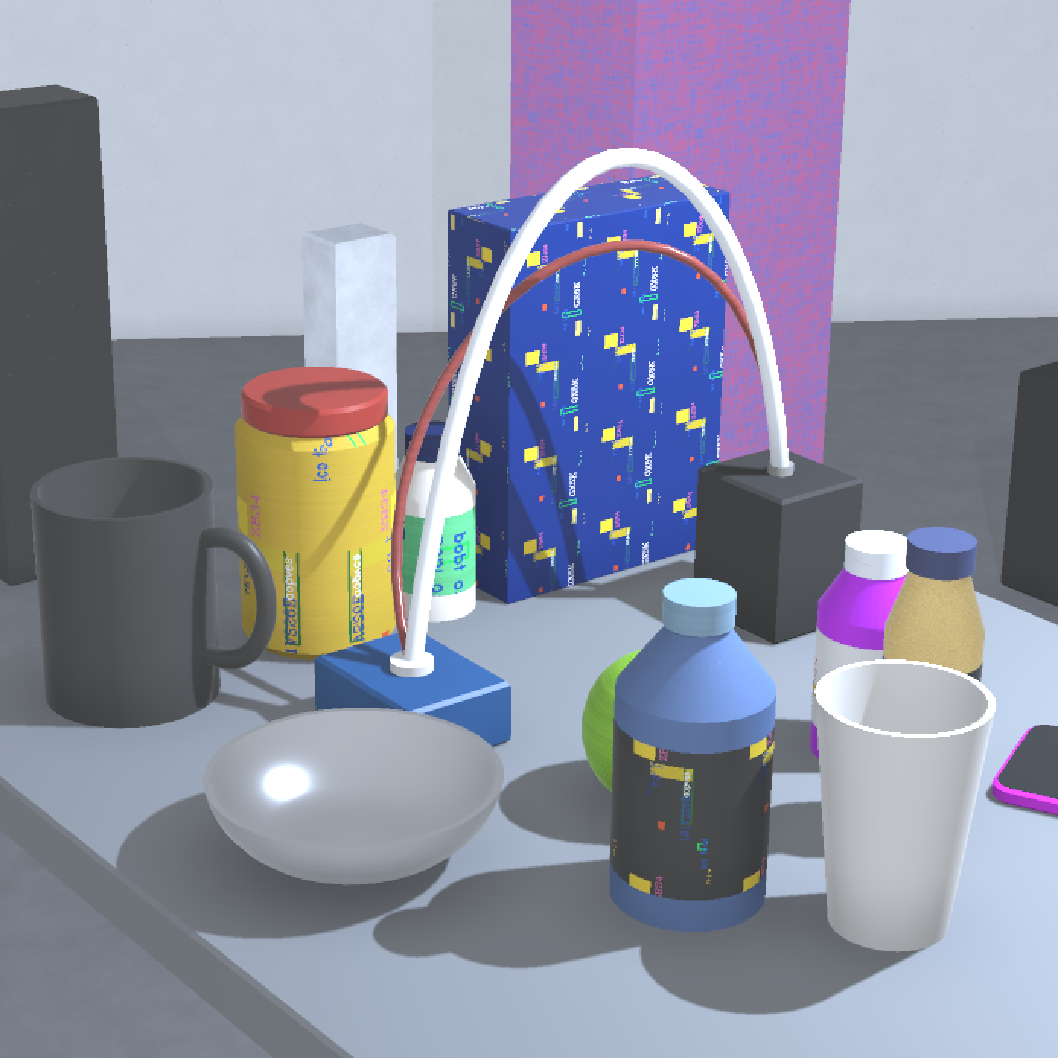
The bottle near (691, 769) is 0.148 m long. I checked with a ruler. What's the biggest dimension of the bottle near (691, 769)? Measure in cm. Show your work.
Real size = 14.8 cm (from the question)
Answer: 14.8 cm
